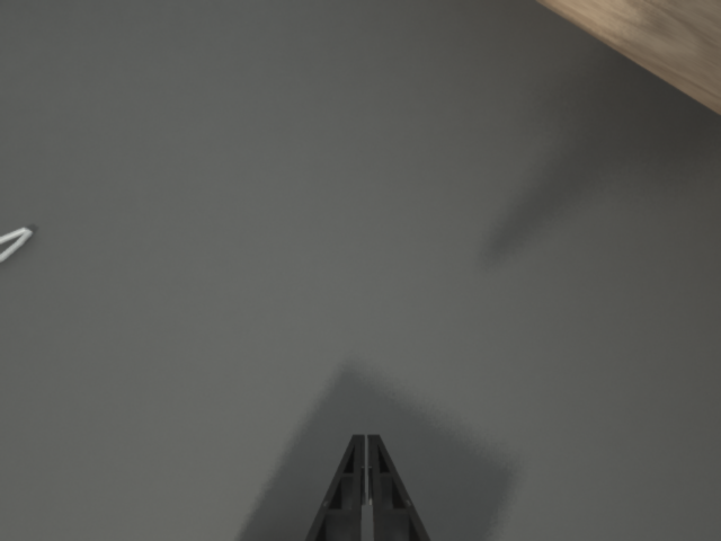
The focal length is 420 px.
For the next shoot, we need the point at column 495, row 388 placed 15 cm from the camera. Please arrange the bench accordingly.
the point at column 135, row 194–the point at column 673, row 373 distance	40.2 cm
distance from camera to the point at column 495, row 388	25 cm
